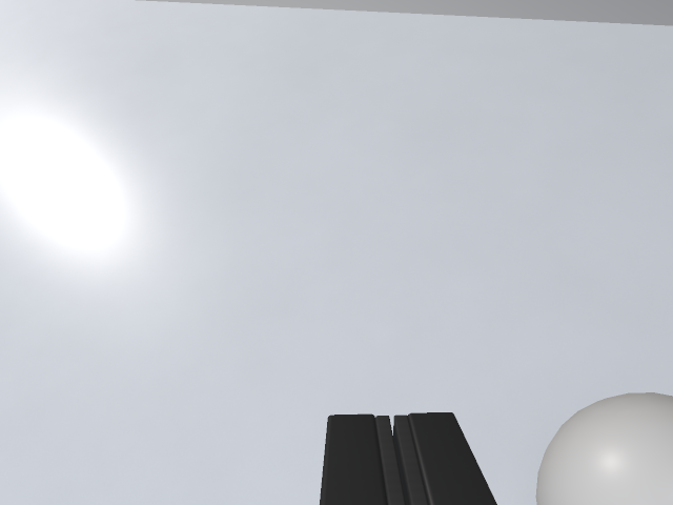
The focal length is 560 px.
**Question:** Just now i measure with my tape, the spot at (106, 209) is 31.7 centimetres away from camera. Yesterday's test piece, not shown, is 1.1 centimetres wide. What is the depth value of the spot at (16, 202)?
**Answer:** 33.3 centimetres.

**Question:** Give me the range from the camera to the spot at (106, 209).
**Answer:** 31.7 centimetres.

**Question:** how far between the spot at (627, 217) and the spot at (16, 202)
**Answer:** 33.2 centimetres.

